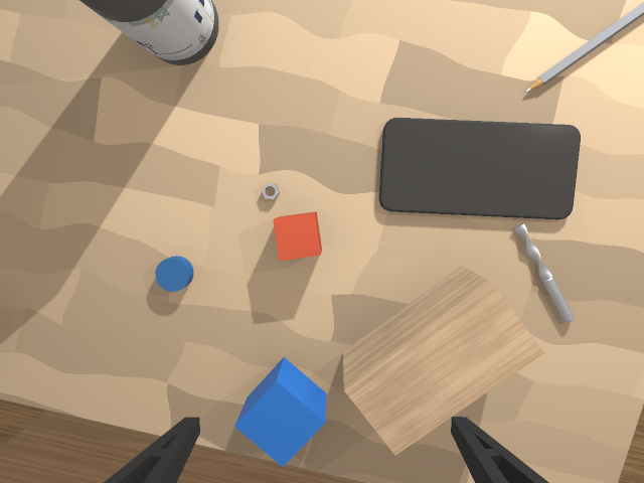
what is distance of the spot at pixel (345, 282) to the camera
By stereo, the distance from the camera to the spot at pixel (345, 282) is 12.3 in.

12.3 in

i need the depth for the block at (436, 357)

9.9 in

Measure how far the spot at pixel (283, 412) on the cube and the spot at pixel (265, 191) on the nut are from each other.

5.6 in

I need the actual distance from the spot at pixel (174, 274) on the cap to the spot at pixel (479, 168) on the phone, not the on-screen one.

8.4 in

